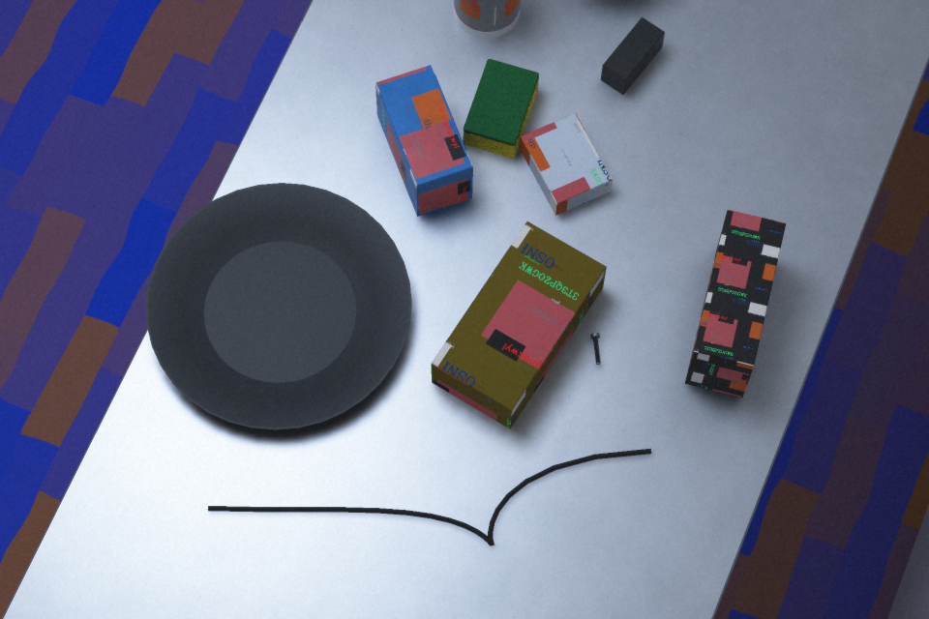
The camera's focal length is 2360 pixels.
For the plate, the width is 0.26 m.
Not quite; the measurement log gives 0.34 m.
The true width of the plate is 0.34 m.
